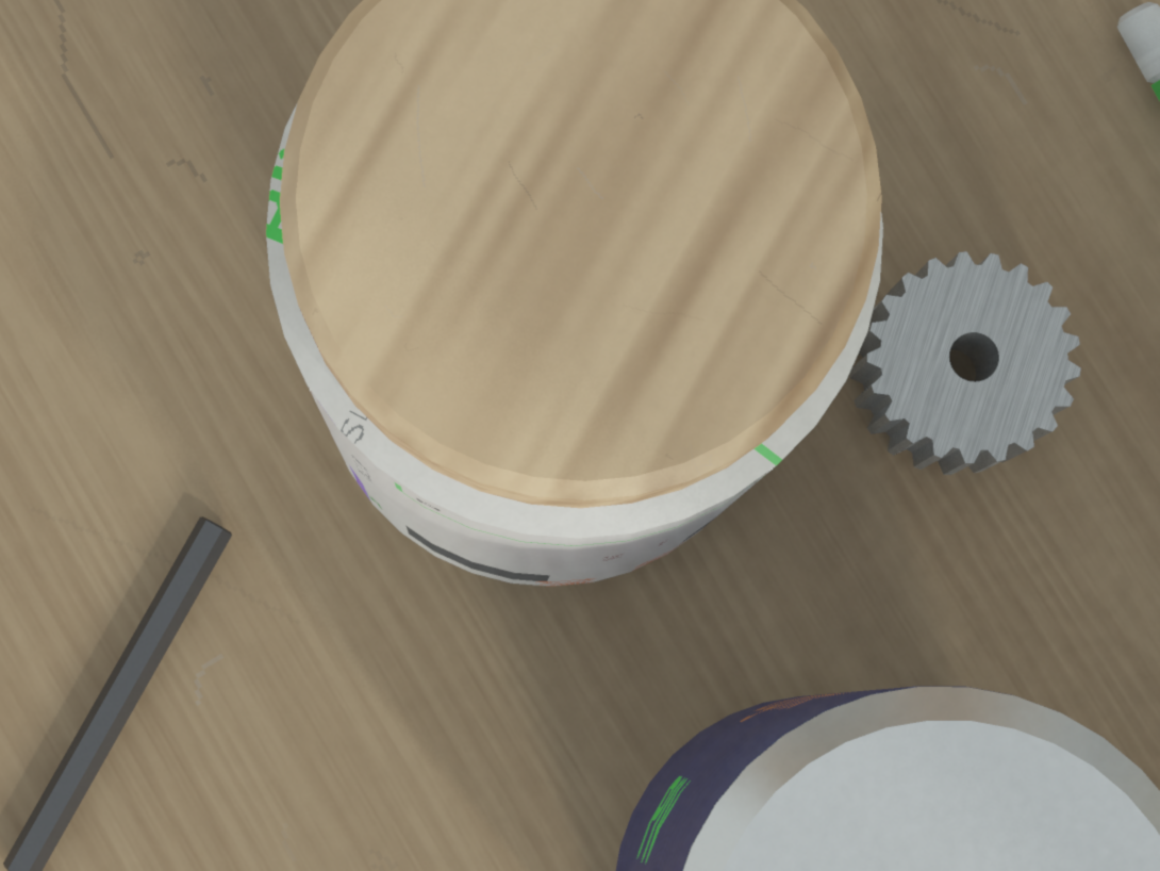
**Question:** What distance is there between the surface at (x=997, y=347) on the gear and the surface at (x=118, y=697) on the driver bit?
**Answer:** about 153 millimetres

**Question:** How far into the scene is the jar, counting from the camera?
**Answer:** about 291 millimetres

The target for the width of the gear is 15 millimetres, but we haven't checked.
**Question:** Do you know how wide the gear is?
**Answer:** about 37 millimetres

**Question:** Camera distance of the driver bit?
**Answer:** about 412 millimetres

